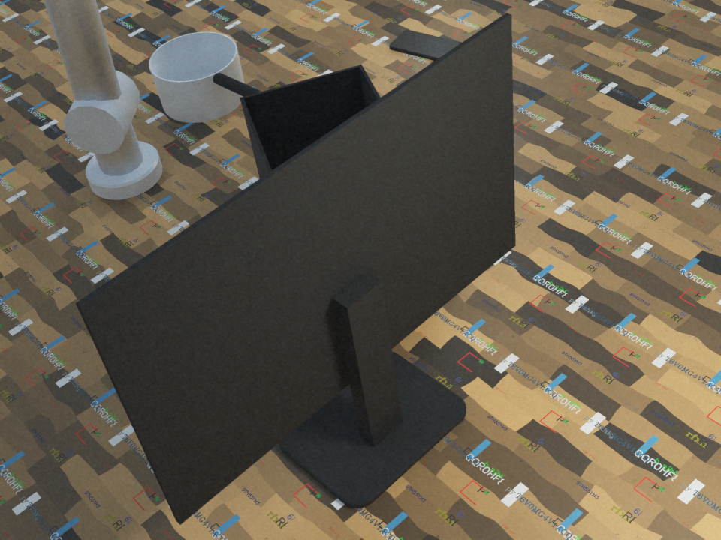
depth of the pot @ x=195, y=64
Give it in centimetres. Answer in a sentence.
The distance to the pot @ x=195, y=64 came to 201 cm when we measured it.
The stated value is 201 centimeters.
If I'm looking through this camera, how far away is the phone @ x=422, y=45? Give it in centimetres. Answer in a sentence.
That's 199.7 centimeters.
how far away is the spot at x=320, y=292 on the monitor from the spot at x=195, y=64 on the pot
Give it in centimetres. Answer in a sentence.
I get 101.7 centimeters.
